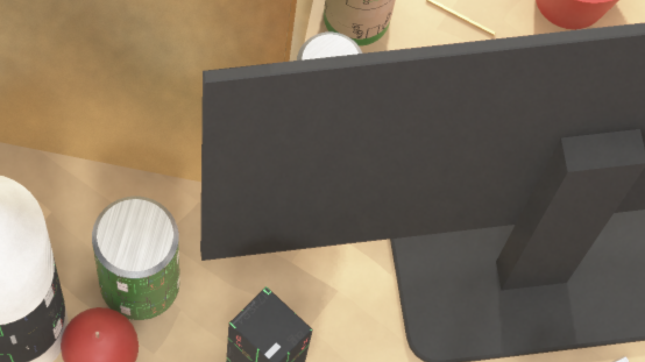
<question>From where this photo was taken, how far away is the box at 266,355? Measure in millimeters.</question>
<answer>It's about 1223 mm away.</answer>
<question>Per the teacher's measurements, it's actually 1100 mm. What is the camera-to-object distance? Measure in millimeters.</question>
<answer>The camera is 1100 mm from the box at 266,355.</answer>
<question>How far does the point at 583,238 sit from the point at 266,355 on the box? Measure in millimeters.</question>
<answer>248 mm</answer>
